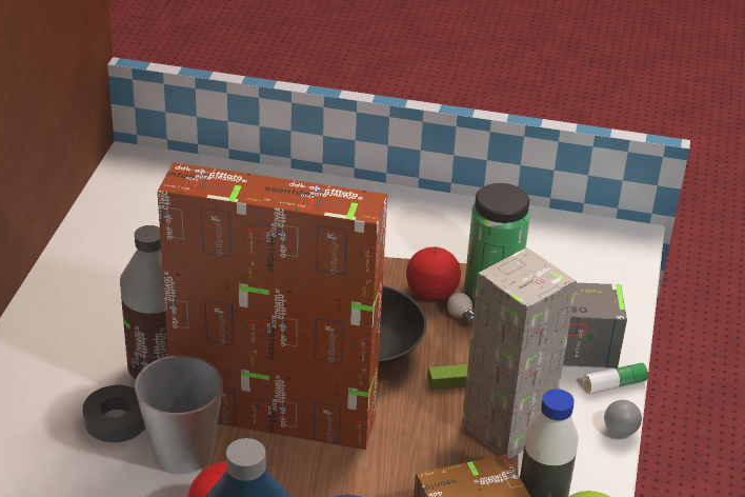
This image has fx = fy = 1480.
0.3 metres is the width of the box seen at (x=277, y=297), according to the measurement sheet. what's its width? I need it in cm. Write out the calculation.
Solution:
Actual size ≈ 30.0 cm (from the question)
So the width is 30.0 cm.
